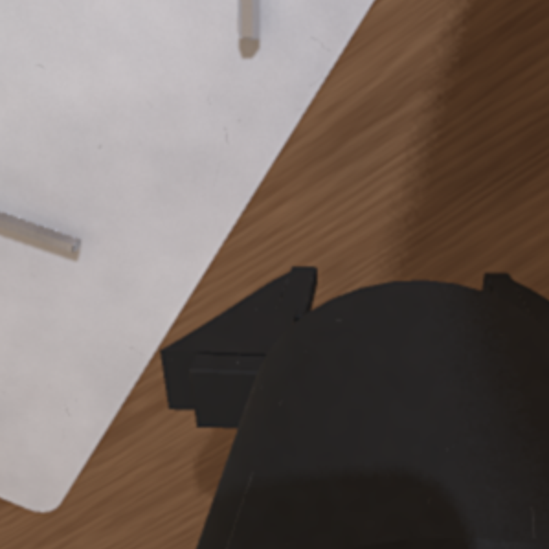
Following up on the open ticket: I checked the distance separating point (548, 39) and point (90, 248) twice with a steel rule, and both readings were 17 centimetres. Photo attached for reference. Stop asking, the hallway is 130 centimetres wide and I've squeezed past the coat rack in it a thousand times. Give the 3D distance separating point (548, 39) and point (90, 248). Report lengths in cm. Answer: From what you told me, 17 centimetres.
